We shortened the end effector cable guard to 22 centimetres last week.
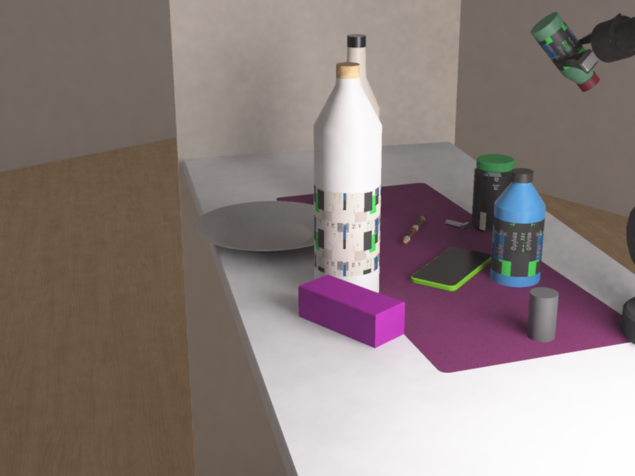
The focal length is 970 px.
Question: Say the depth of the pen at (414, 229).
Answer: About 154.3 centimetres

